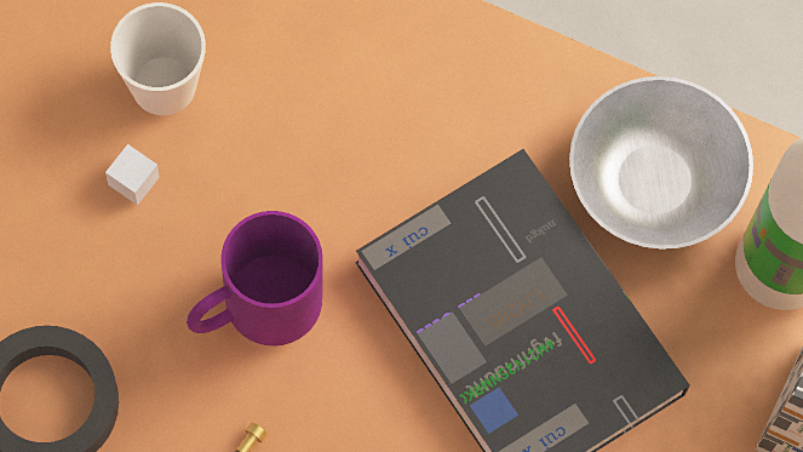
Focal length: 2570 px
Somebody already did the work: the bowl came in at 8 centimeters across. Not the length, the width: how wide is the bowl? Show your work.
Actual span ≈ 8.0 cm, as given
There's nothing to calculate: the width is 8.0 cm.
